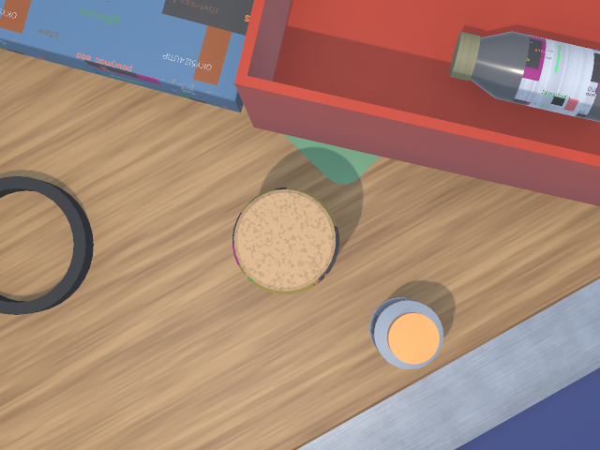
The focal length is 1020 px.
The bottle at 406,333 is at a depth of 0.601 m.
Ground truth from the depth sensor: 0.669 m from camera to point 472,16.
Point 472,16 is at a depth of 0.669 m.
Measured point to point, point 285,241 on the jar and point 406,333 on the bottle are 0.093 m apart.
